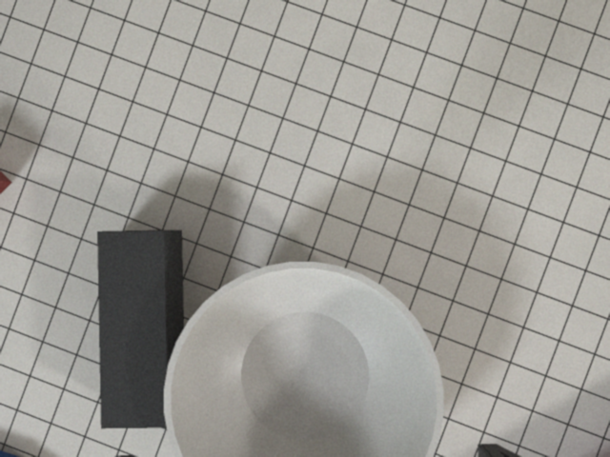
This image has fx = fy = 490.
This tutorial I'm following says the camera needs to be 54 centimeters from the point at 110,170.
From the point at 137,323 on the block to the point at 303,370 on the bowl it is 8.6 centimeters.
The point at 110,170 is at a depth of 25.9 centimeters.
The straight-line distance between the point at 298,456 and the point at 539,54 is 23.9 centimeters.
